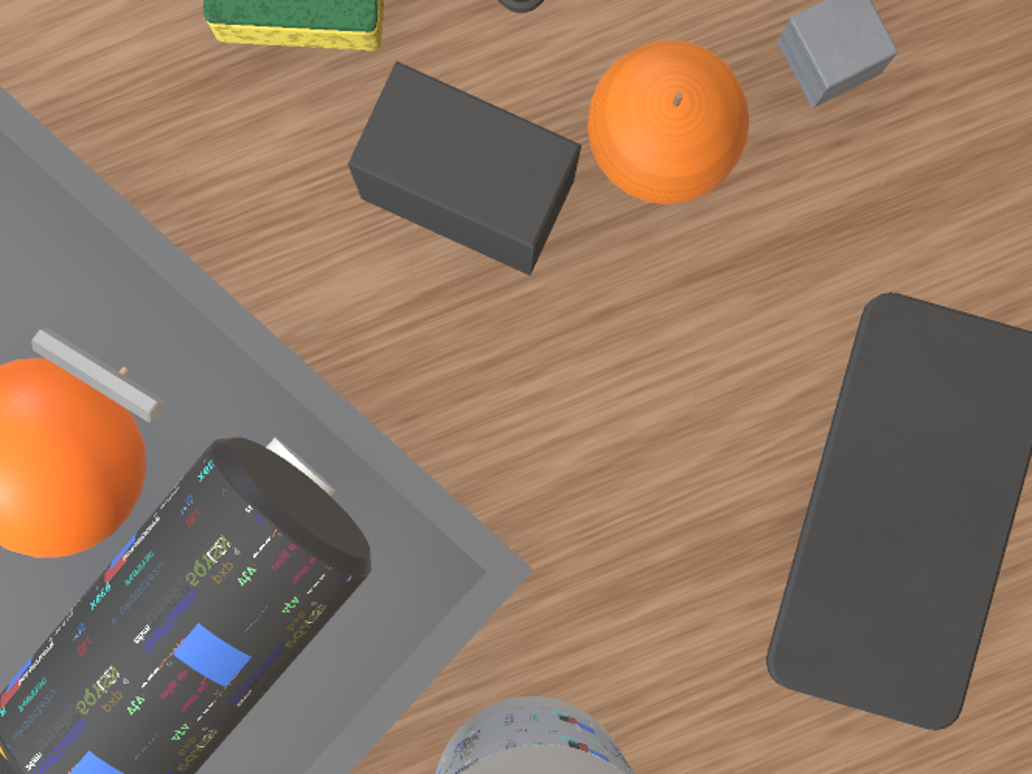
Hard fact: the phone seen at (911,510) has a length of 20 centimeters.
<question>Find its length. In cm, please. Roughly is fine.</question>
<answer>20 centimeters</answer>
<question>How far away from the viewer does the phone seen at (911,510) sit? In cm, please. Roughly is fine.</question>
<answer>78 centimeters</answer>
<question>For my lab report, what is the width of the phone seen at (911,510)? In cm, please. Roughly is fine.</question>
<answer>10 centimeters</answer>
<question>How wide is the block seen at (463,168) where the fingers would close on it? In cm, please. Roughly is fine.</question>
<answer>9 centimeters</answer>
